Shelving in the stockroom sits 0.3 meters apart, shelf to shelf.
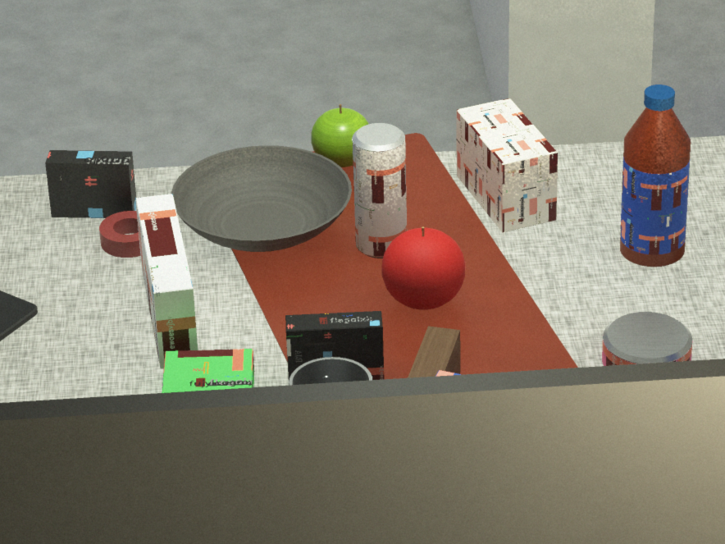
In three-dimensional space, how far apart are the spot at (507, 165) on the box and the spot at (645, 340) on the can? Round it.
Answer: 0.3 meters
